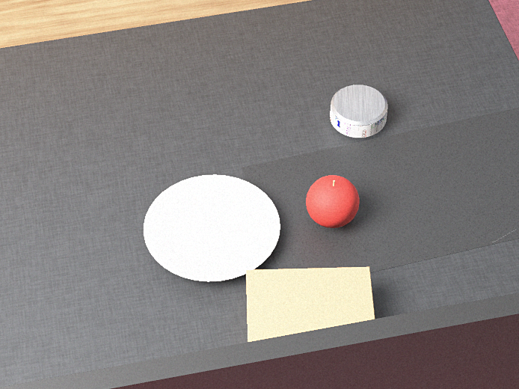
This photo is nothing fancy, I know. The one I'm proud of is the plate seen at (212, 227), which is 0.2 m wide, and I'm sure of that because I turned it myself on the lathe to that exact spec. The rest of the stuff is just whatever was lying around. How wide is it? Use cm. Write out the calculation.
Real size ≈ 20.0 cm (your figure)
No estimate is needed, so the answer is 20.0 cm.
